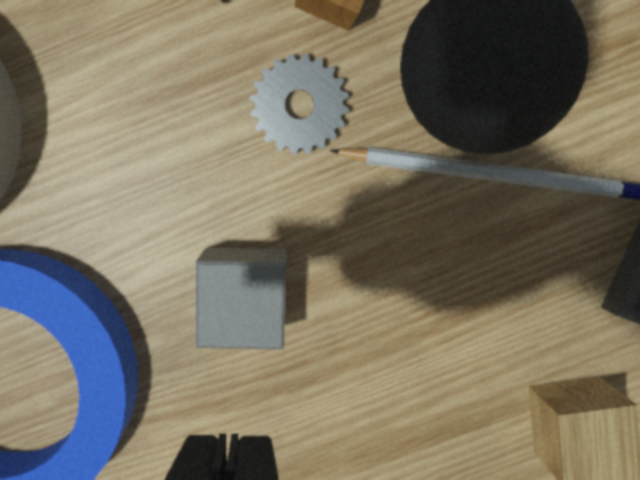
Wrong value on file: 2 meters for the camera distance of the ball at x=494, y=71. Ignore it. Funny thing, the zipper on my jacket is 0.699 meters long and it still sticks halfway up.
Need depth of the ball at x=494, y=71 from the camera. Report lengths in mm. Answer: 213 millimetres
